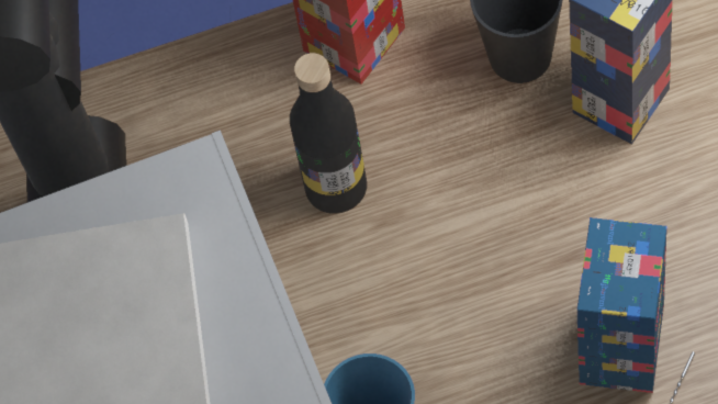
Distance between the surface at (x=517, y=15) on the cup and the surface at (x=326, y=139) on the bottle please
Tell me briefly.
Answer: Somewhere around 28 centimetres.
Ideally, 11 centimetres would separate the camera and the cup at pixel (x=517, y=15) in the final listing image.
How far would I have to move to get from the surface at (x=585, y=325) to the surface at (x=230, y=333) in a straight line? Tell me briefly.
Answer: Roughly 34 centimetres.
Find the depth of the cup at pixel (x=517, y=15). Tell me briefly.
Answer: The camera is 266 centimetres from the cup at pixel (x=517, y=15).
